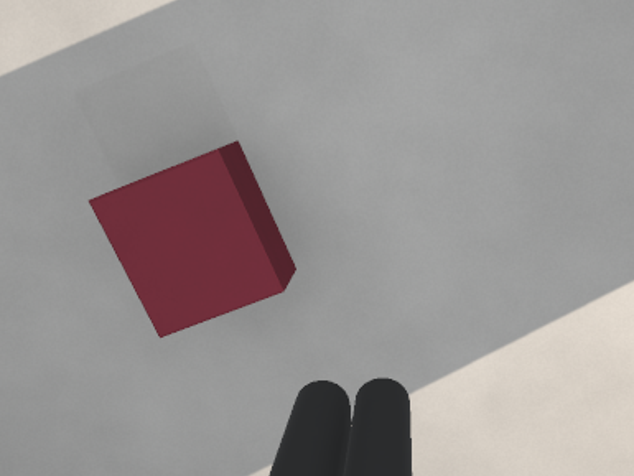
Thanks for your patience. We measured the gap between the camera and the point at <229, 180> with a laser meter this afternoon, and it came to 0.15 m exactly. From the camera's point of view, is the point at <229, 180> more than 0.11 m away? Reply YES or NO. YES
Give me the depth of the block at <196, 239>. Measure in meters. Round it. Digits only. 0.16
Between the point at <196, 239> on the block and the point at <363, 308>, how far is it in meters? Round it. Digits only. 0.05
